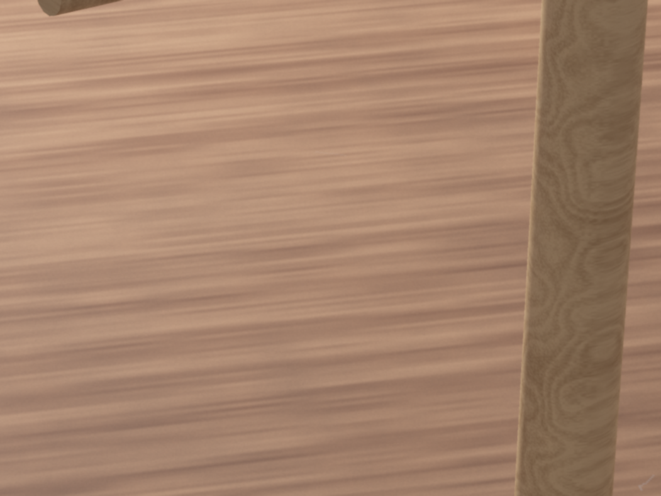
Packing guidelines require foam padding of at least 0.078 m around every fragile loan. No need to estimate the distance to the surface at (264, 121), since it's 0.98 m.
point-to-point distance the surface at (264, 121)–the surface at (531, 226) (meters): 0.325
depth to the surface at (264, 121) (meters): 0.98
